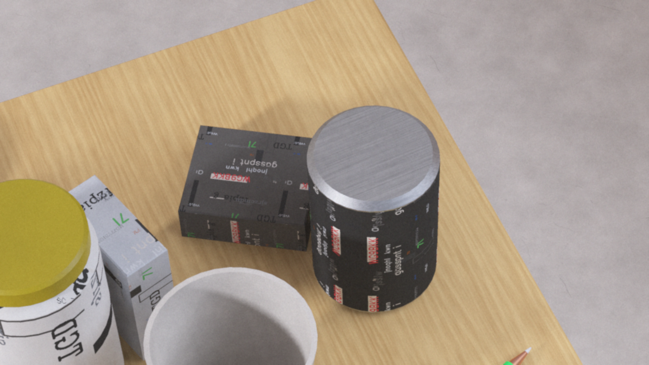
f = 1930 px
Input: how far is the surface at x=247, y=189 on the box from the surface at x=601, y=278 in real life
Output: 1034 millimeters
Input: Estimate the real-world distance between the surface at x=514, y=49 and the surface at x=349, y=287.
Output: 1247 millimeters
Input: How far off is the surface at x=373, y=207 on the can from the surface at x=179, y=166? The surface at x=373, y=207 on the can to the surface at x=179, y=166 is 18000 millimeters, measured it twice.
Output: It looks closer to 196 millimeters, so I'd double-check that 18000 millimeters.
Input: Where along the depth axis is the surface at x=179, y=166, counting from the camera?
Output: 1205 millimeters
